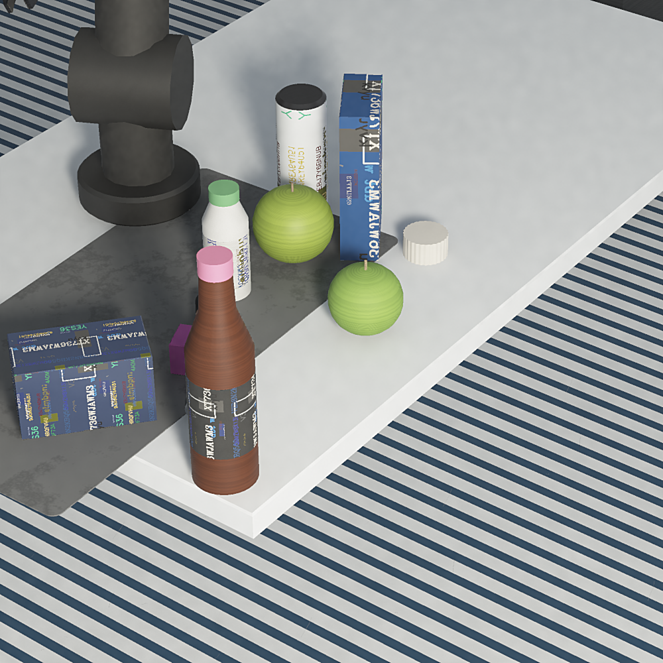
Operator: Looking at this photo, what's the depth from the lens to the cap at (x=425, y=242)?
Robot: ~6.8 feet
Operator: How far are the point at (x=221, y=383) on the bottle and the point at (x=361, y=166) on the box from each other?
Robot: ~1.3 feet
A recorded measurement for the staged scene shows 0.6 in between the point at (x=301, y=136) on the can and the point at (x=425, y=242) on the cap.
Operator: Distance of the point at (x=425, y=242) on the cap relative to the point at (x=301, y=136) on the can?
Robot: I think there's been a mix-up: it looks like 0.6 feet, not 0.6 in.
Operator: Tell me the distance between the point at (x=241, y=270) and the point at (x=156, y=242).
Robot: ~0.5 feet
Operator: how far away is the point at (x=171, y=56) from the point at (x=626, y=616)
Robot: ~3.2 feet
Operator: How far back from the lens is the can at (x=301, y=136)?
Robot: ~6.9 feet
